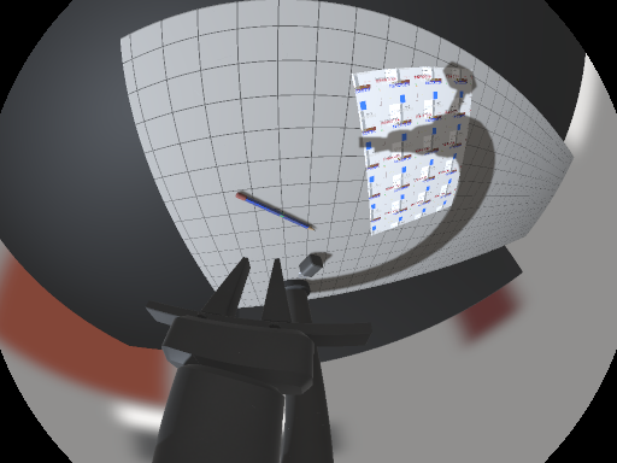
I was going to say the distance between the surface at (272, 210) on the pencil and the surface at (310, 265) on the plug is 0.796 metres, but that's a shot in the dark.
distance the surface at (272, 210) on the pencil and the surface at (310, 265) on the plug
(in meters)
0.141
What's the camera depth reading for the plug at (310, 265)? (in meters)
0.385
